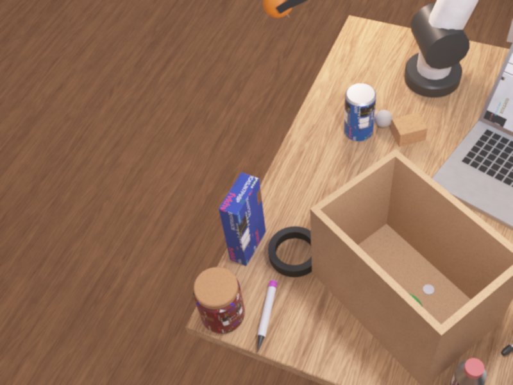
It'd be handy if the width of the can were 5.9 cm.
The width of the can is 6.5 cm.
